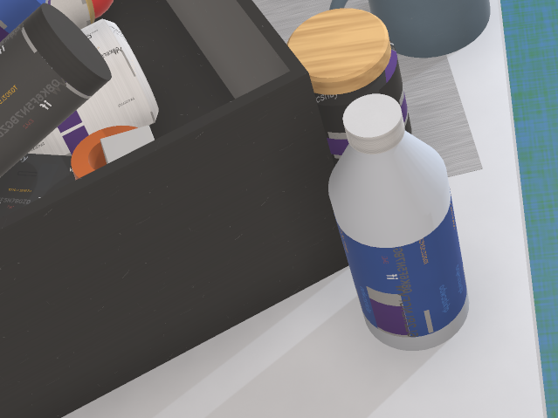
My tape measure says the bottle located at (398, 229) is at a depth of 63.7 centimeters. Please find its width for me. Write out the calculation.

Distance ~ 63.7 cm, as given
Opposite edges: (341, 237), (452, 206)
Apparent size = sqrt((452 - 341)**2 + (237 - 206)**2) = 115 px
Focal length ~ 1270 px
Actual size = distance * apparent size / focal length = 63.7 * 115 / 1270 = 5.8 cm
